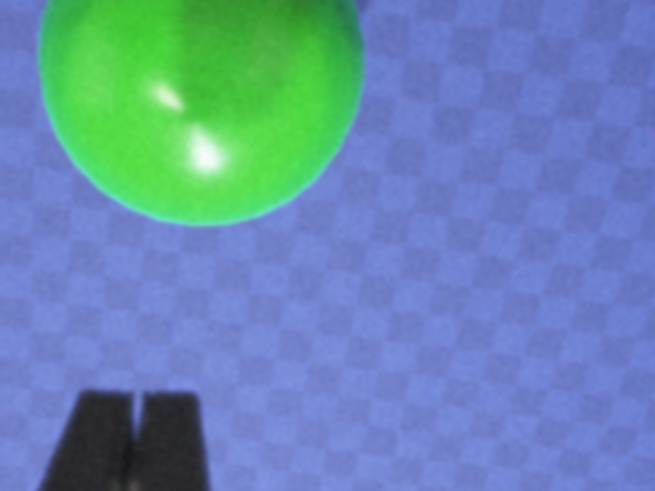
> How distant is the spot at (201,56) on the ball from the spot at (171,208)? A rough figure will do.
About 3cm apart.
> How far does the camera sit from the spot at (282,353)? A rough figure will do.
Close to 24cm.
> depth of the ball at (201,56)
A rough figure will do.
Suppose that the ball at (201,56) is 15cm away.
15cm, as you mentioned.
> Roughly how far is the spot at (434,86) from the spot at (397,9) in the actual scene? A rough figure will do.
It comes to 2cm.
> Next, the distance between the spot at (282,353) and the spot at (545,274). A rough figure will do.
It comes to 6cm.
